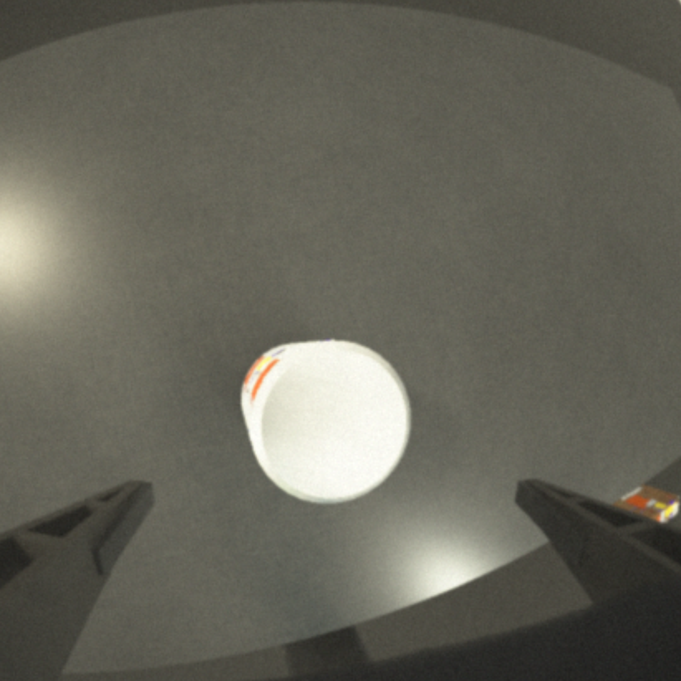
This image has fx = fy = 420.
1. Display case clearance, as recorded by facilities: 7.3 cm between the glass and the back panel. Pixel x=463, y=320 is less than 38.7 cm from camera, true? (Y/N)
Y
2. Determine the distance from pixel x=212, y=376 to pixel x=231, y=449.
5.2 cm
